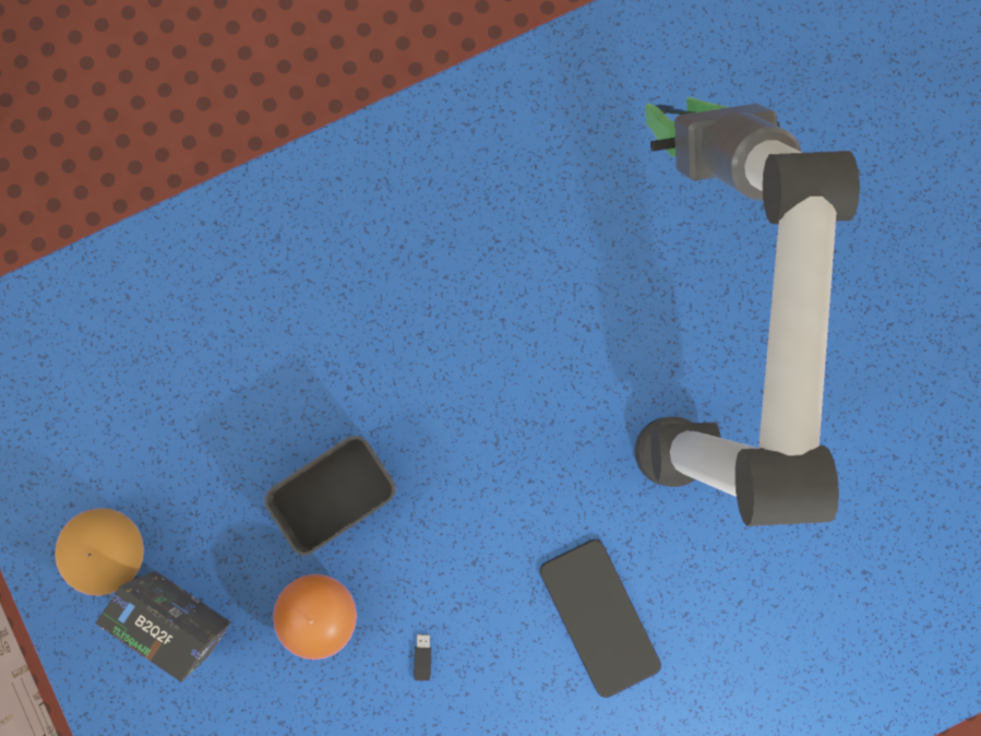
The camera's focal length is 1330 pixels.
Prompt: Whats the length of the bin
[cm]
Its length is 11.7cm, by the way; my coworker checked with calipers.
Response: 11.7cm

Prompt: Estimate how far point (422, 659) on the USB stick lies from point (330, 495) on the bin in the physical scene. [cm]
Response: 18.2cm

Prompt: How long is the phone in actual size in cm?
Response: 14.2cm

